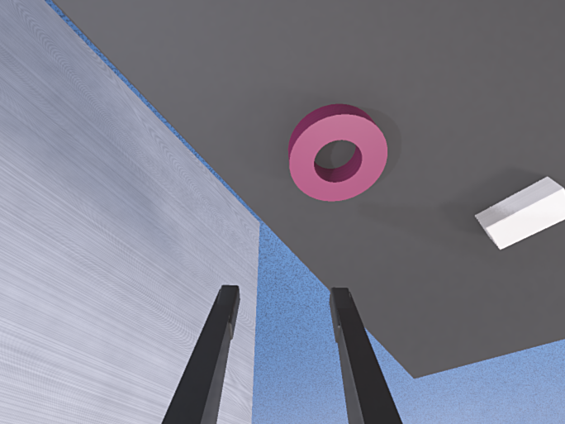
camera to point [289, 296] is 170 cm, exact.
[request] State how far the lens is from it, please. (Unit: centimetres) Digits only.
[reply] 170
